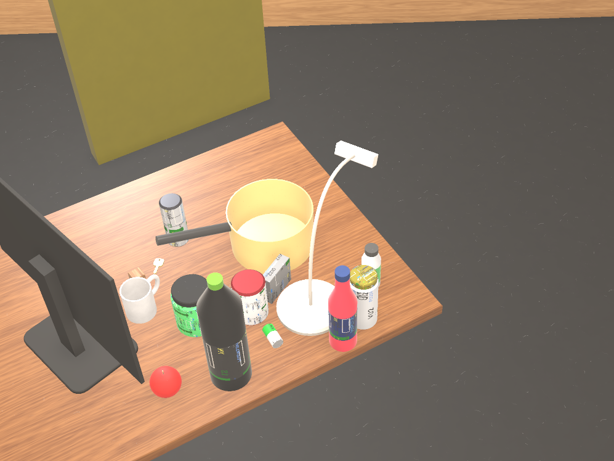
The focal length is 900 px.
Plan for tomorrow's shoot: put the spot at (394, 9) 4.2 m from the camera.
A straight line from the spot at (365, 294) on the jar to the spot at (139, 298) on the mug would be 0.53 m long.
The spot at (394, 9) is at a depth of 4.3 m.
